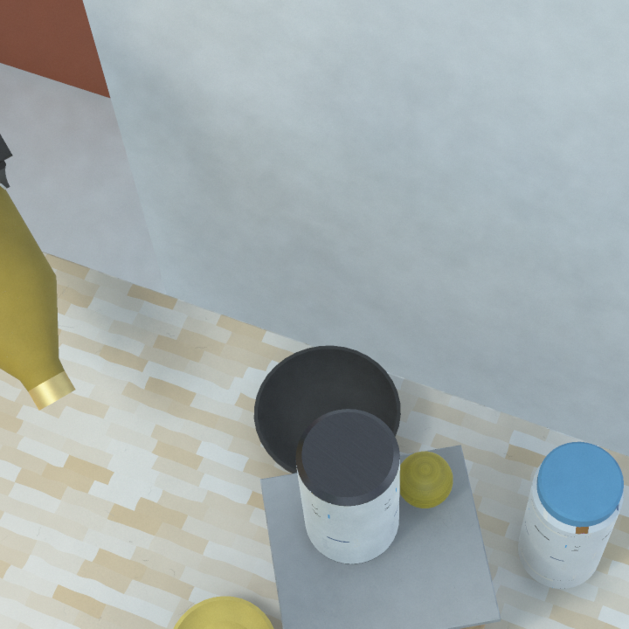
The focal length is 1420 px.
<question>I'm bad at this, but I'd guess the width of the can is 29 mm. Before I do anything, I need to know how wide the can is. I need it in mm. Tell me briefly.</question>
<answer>Something like 62 mm.</answer>
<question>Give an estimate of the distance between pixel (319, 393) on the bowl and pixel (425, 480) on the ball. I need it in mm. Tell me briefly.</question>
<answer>~211 mm</answer>
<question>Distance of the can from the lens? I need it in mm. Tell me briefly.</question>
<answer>885 mm, roughly.</answer>
